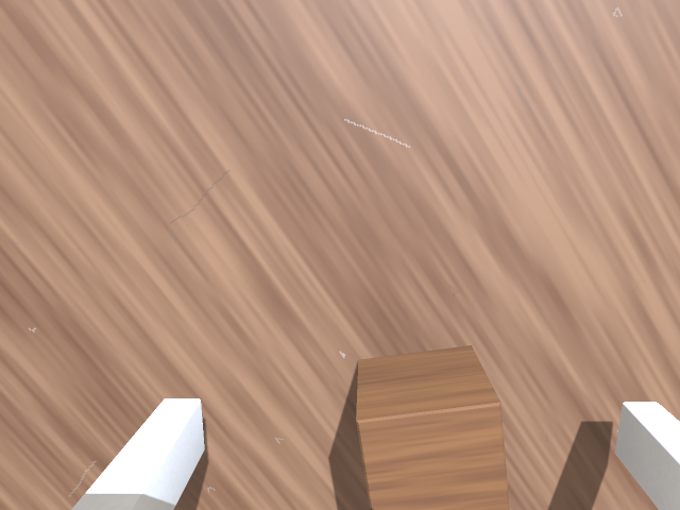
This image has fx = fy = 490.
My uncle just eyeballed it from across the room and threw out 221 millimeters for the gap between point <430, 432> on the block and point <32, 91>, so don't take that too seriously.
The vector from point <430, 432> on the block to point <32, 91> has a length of 104 millimeters.
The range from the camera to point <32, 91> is 105 millimeters.
